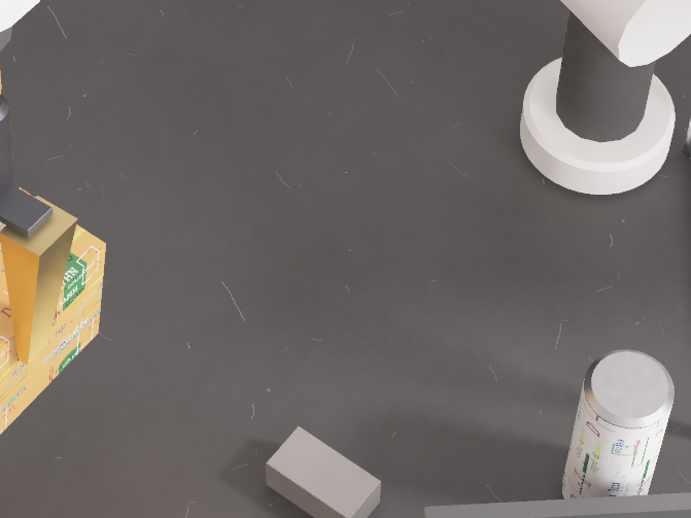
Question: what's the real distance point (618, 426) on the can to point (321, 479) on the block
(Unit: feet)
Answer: Just about 0.7 ft.

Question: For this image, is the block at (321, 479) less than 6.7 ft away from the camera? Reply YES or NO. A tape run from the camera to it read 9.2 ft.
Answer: NO

